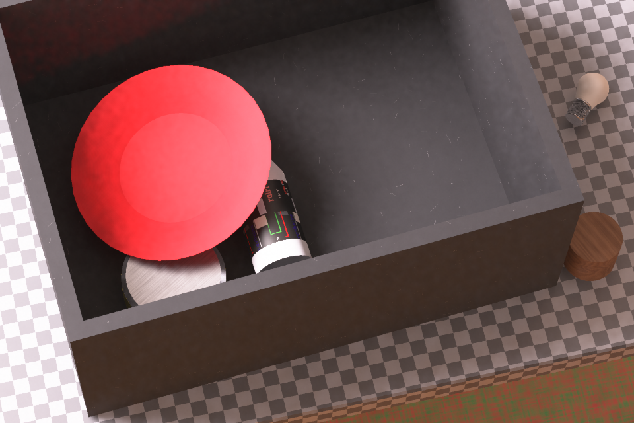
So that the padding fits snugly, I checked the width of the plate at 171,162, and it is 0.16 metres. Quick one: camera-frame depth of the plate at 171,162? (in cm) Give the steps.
True span = 16.0 cm, as given
Edge pixels: (93, 231), (248, 94)
Apparent span = √((248 − 93)² + (231 − 94)²) = 207 px
Focal length ≈ 2060 px
Depth = focal length × true span / apparent span = 2060 × 16.0 / 207 = 159.2 cm
